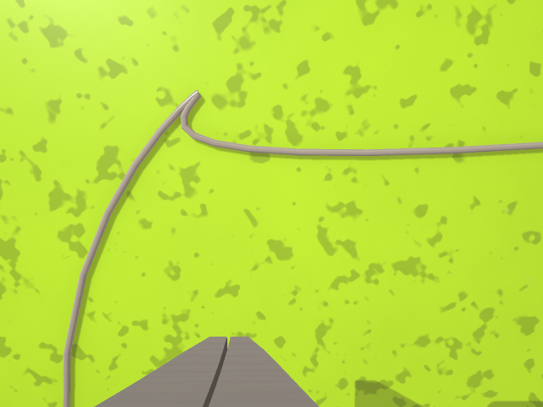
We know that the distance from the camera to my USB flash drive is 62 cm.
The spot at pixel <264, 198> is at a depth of 16.5 cm.
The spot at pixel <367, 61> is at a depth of 15.5 cm.
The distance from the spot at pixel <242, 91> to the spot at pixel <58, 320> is 15.1 cm.
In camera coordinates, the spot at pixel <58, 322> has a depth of 17.4 cm.
